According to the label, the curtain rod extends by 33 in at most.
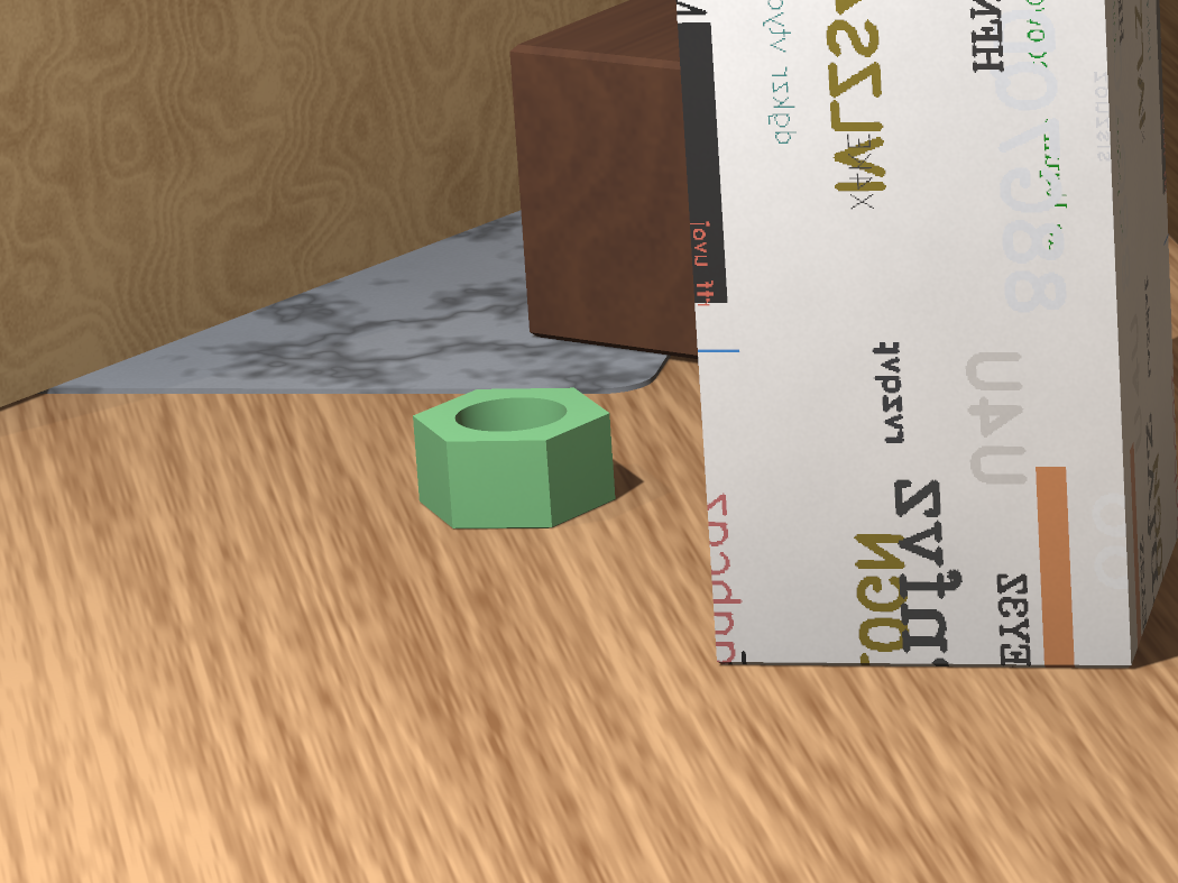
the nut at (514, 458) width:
1.4 in
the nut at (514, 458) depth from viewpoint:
44 in
